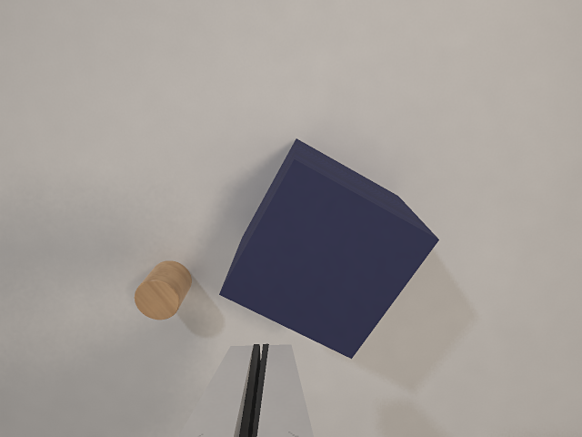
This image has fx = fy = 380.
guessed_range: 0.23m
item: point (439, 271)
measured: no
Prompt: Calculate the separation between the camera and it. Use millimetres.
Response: The z-distance from the camera to point (439, 271) is 177 mm.

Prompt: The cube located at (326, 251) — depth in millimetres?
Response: Seen from the camera, the cube located at (326, 251) lies at a depth of 119 mm.

